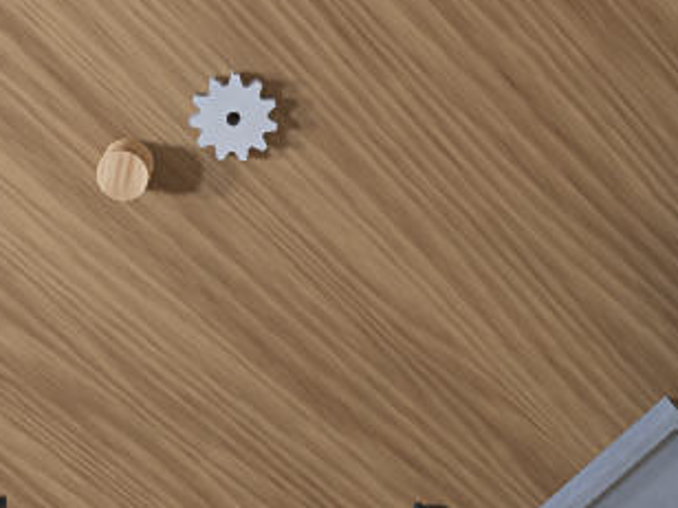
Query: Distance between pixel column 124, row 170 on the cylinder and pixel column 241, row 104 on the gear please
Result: I'd say 5.8 centimetres.
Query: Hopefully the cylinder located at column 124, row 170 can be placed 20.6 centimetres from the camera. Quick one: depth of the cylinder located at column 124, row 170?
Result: Approximately 38.1 centimetres.
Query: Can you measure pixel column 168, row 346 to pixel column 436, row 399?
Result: ~13.8 centimetres
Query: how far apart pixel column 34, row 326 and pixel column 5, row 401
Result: The distance is about 4.7 centimetres.
